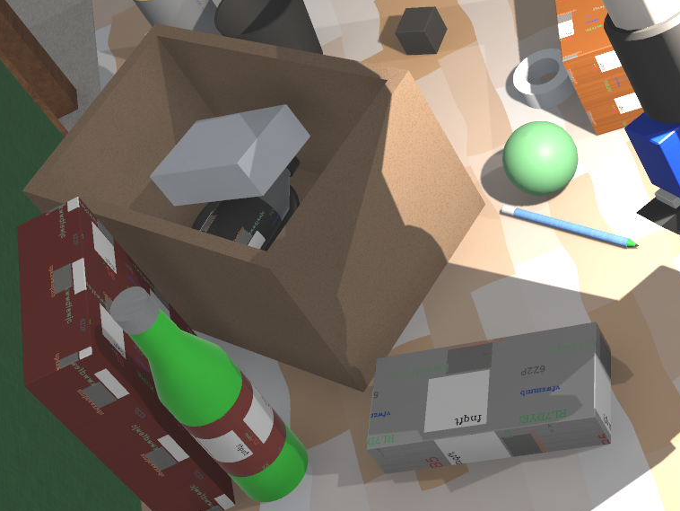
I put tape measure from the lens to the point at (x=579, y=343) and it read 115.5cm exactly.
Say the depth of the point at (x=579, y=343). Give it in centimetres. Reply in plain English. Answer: The camera sees the point at (x=579, y=343) at a depth of 115.5cm.
